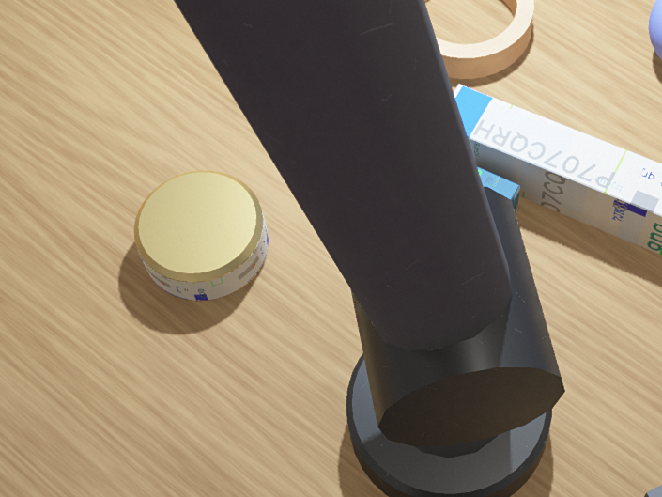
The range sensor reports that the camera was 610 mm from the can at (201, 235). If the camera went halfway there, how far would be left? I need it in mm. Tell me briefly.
That comes to 305 mm.
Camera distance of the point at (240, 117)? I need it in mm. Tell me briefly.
680 mm.
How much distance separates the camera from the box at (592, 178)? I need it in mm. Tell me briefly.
Depth: 598 mm.
